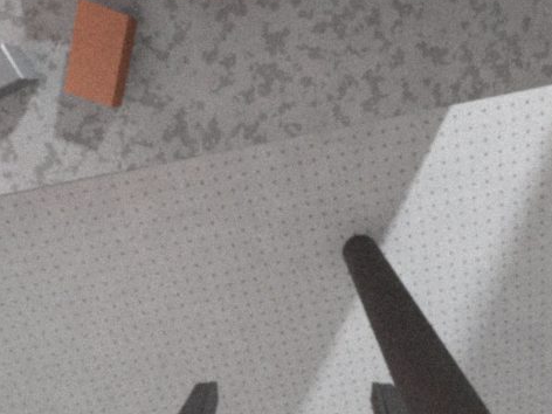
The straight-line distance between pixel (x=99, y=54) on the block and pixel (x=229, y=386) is 100.2 centimetres.
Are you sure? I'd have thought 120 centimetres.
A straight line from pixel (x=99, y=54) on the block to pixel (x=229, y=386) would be 100.2 centimetres long.
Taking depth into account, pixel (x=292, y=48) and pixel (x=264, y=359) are 93.1 centimetres apart.
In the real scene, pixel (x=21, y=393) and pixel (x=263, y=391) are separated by 65.4 centimetres, point to point.
